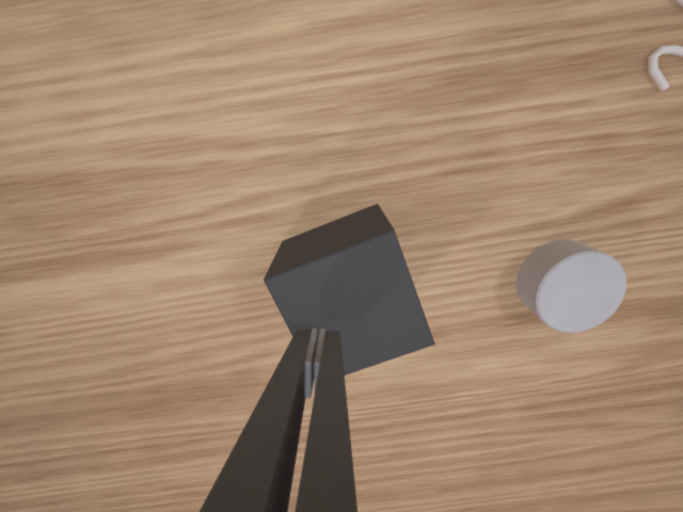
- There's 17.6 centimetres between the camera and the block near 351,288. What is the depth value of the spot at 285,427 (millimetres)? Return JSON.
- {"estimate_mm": 101}
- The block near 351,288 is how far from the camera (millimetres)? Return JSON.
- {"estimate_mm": 176}
